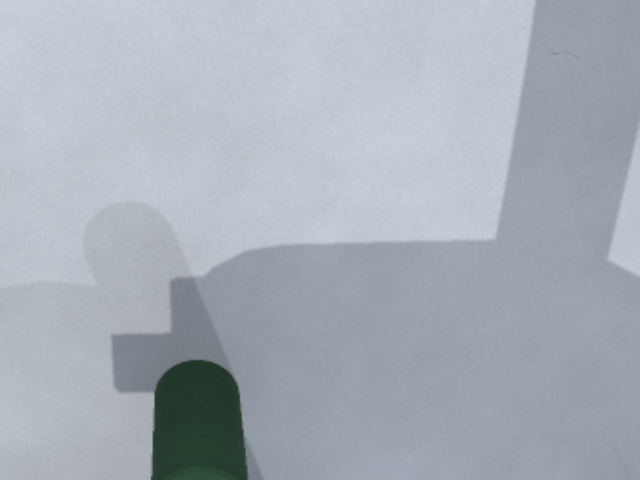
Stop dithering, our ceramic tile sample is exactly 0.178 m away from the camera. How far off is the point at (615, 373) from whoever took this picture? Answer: 0.254 m.
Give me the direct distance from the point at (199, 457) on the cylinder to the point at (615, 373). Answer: 0.104 m.
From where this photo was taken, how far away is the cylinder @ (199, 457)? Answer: 0.204 m.
